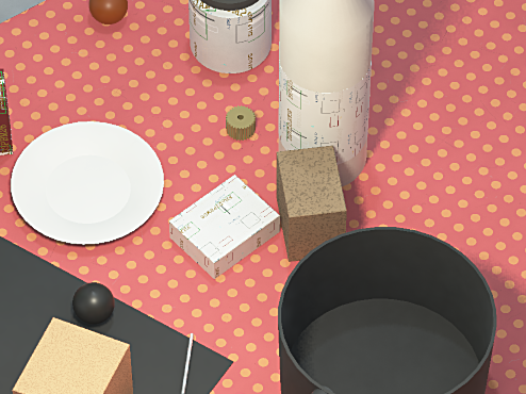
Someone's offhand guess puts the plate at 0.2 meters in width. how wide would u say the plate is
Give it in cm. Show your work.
Distance ≈ 271.0 cm
Edges: (11, 182), (163, 182)
Size in the image = 163 - 11 = 152 px
Focal length ≈ 2770 px
Physical size = distance · size in the image / focal length = 271.0 · 152 / 2770 = 14.9 cm
